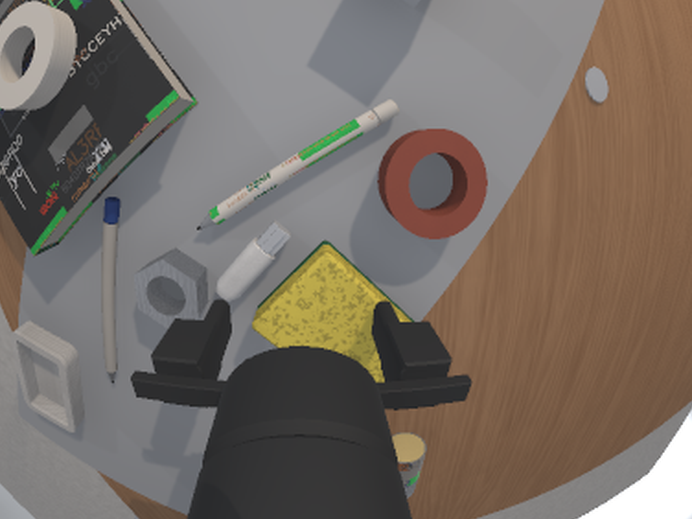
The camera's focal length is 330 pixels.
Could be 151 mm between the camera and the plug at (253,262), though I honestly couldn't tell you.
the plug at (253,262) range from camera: 171 mm
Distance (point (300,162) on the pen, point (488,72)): 121 mm
